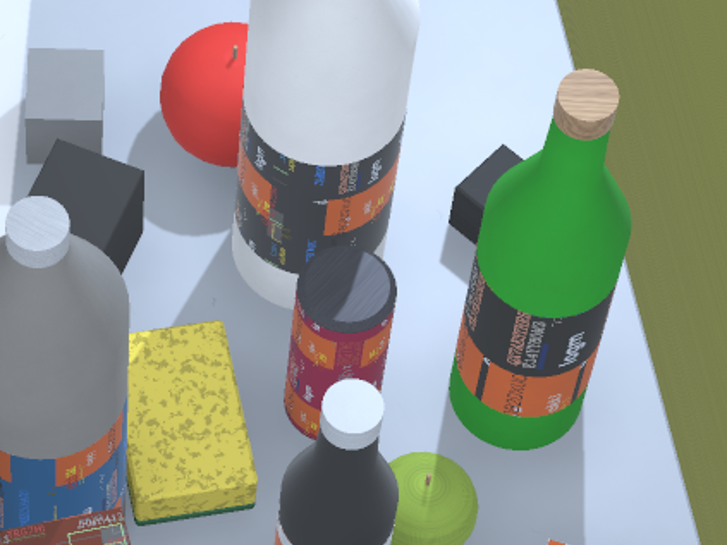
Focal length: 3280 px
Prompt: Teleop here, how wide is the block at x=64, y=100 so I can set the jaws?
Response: 0.04 m.

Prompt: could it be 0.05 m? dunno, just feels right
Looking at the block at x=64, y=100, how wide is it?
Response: 0.04 m.

